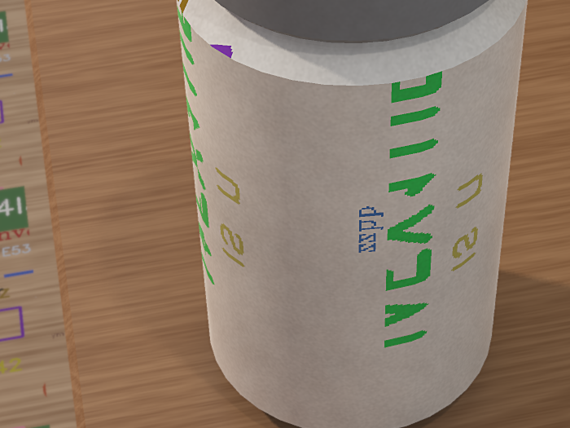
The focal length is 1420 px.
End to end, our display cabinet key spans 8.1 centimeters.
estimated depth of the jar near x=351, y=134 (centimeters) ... 23.2
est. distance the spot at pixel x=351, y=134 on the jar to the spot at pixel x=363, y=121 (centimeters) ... 0.3
